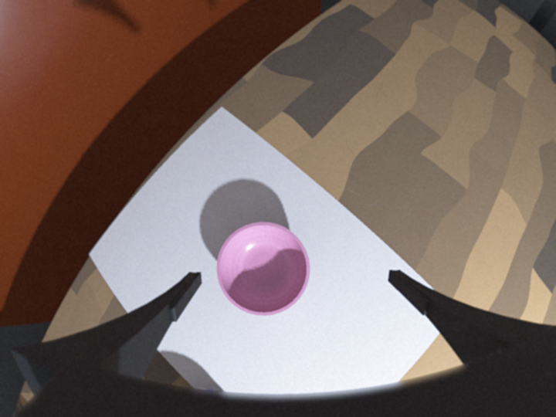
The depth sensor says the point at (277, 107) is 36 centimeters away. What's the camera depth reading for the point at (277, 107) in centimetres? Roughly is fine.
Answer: 36 centimeters.
